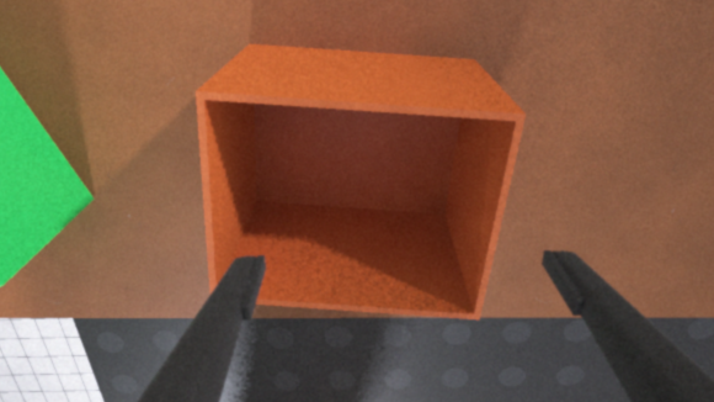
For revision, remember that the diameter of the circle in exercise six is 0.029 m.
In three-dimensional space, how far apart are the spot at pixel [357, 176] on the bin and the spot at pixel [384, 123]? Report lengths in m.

0.031

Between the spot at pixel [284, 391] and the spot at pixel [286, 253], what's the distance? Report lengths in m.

0.151

